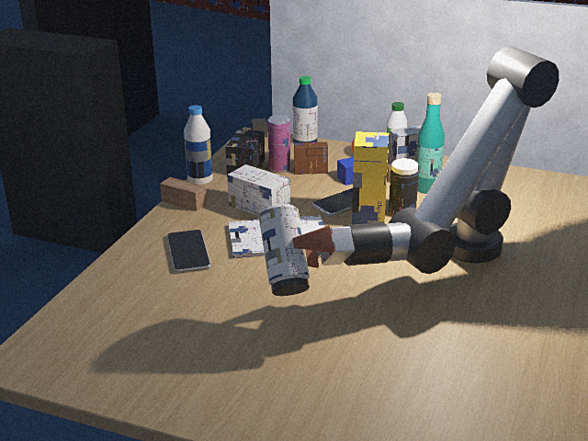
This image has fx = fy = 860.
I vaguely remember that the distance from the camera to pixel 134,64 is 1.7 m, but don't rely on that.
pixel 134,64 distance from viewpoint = 4.2 m.
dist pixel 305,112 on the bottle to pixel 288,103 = 0.4 m.
